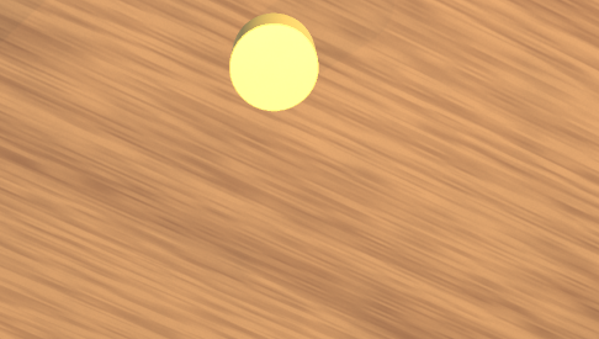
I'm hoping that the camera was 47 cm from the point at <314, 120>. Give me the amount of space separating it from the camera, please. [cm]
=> 36 cm.
